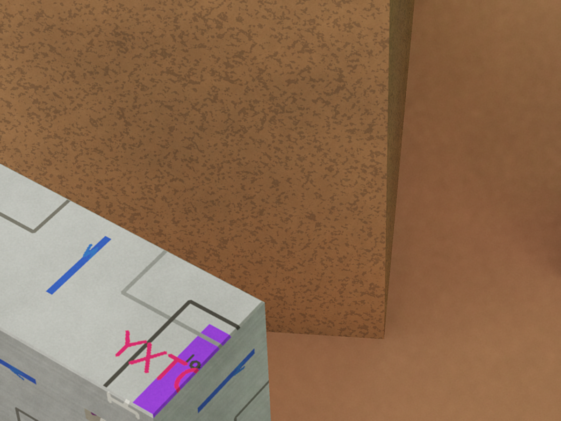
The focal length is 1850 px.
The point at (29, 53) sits 79.3 centimeters from the camera.
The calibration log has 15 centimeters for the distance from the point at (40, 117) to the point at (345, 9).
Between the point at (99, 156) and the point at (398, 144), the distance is 18.2 centimeters.
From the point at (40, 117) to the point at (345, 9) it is 15 centimeters.
